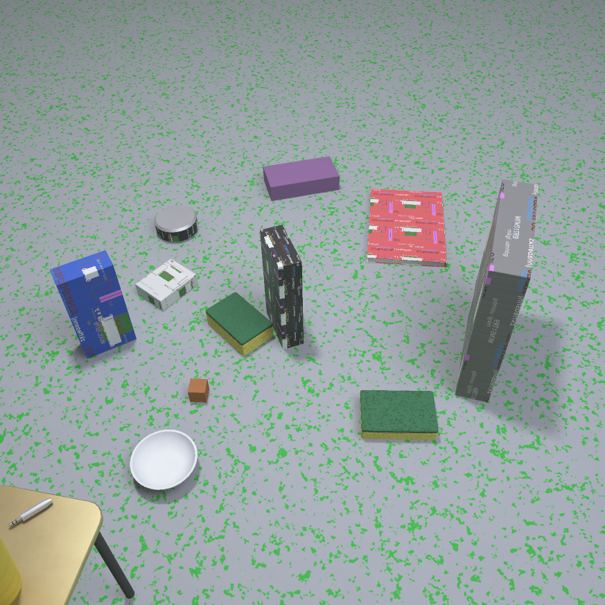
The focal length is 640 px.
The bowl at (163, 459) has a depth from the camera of 934 millimeters.
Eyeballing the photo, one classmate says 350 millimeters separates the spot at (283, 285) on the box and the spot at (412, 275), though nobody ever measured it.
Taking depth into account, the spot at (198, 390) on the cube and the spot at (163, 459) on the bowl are 117 millimeters apart.
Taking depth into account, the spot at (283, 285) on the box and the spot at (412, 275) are 330 millimeters apart.
